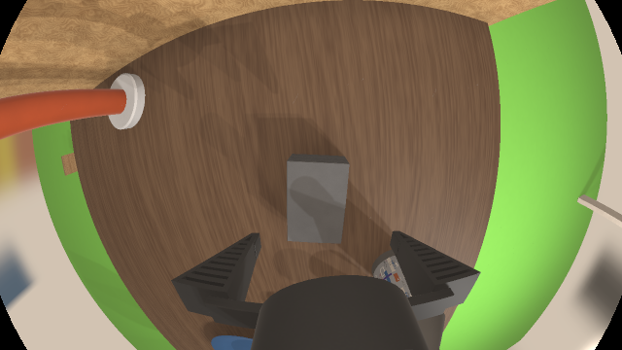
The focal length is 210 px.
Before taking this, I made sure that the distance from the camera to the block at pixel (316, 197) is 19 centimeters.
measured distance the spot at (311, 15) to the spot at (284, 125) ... 12.8 centimeters.
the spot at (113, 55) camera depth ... 14.6 centimeters.
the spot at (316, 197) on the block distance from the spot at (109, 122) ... 34.5 centimeters.
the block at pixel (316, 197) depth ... 19 centimeters.
